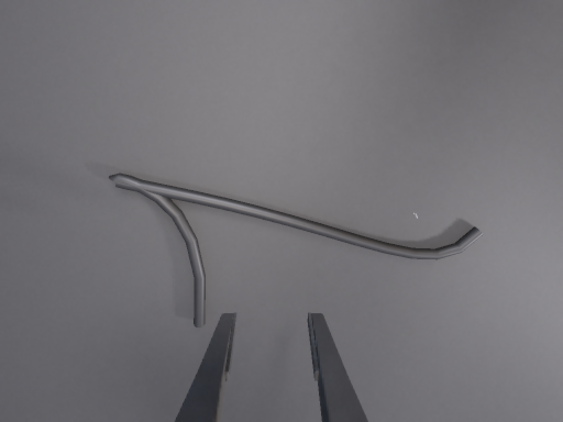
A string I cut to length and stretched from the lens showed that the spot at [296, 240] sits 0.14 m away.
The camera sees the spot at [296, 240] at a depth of 0.14 m.
